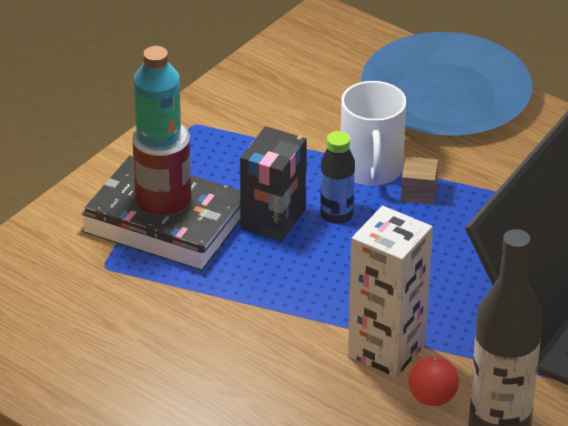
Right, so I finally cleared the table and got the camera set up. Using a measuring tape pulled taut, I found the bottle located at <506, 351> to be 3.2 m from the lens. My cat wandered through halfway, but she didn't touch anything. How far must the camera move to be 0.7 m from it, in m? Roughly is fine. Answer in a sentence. That comes to 2.5 m.
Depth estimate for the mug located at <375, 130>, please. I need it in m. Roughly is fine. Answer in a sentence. The depth is 3.7 m.
